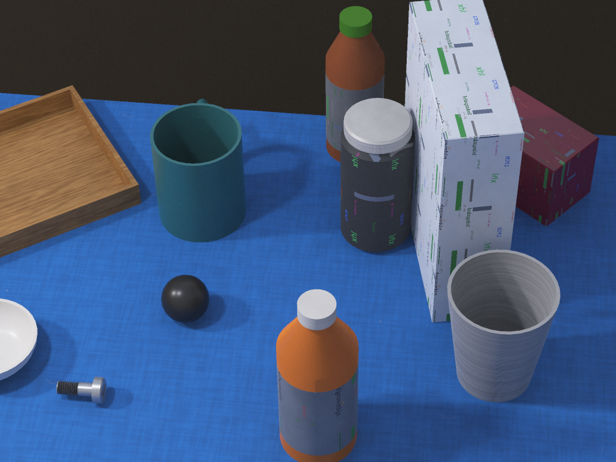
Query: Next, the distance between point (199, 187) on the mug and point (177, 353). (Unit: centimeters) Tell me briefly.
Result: About 15 cm.
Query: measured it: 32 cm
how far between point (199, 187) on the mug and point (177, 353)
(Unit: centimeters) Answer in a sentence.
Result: I get 32 cm.
